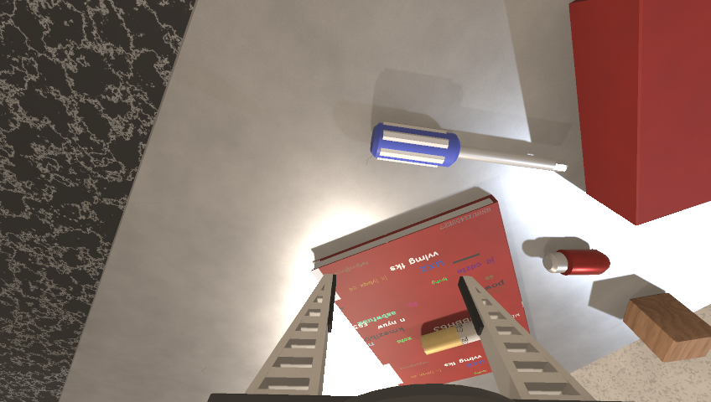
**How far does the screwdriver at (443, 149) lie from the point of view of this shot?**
Estimated at 7 inches.

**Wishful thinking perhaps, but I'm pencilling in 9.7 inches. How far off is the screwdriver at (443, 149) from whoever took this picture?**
7 inches, roughly.

